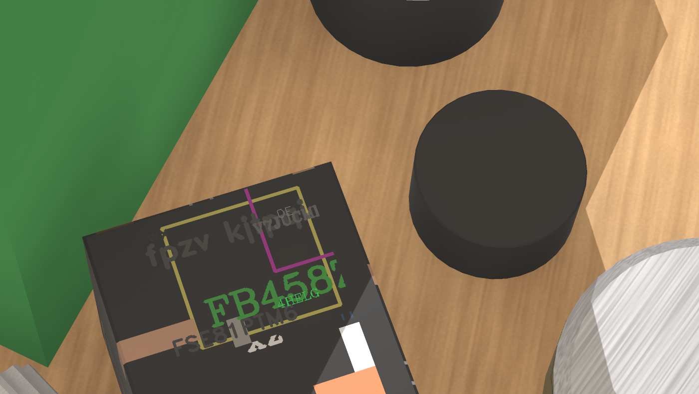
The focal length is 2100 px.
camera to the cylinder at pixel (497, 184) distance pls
576 mm
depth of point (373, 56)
615 mm
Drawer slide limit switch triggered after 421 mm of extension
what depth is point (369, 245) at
593 mm
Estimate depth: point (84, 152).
519 mm
